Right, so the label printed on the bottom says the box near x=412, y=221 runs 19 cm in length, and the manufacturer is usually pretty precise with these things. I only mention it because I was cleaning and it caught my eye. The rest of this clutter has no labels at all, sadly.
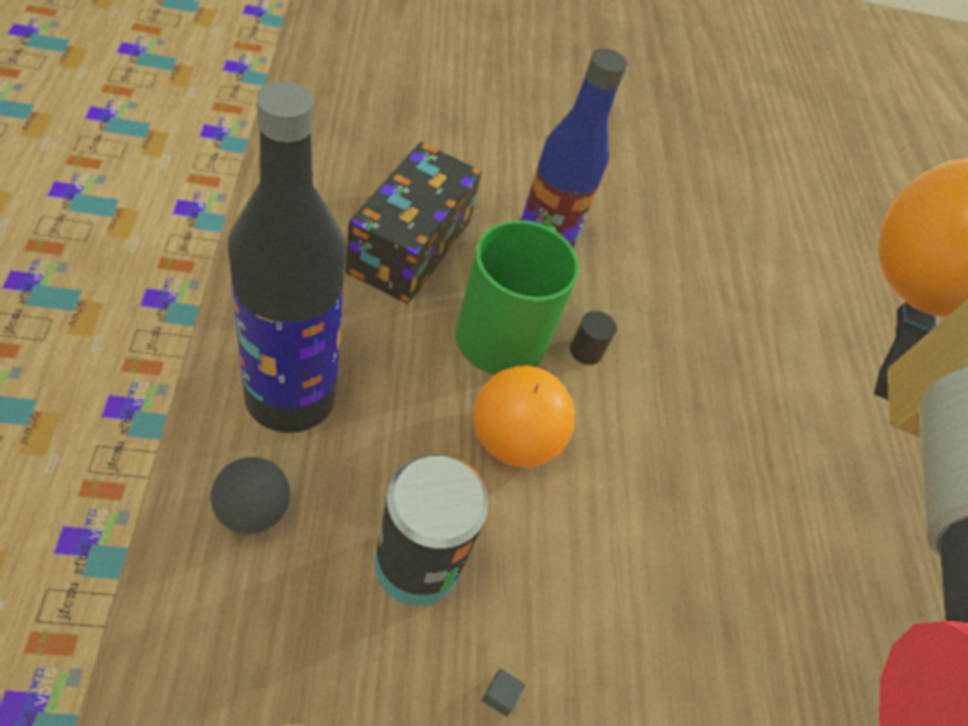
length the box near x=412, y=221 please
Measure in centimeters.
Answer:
19 centimeters.
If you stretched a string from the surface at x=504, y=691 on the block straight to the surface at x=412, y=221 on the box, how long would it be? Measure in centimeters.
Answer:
50.5 centimeters.
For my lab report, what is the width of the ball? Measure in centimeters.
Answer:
6.9 centimeters.
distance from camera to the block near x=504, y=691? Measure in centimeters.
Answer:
69.8 centimeters.
